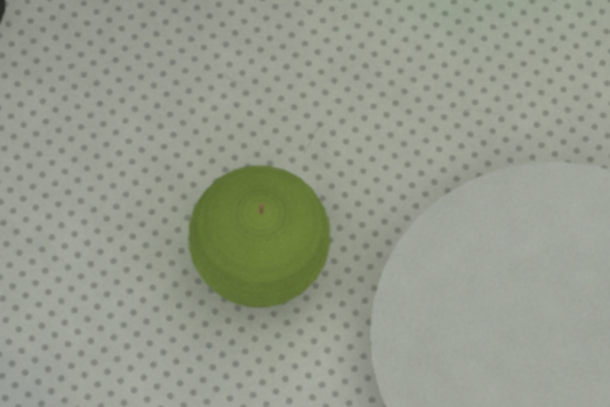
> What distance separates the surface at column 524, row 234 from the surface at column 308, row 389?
16 cm
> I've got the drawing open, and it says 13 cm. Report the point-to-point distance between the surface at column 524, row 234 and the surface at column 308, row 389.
13 cm
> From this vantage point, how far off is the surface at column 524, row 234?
137 cm
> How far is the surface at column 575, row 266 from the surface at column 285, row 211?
15 cm
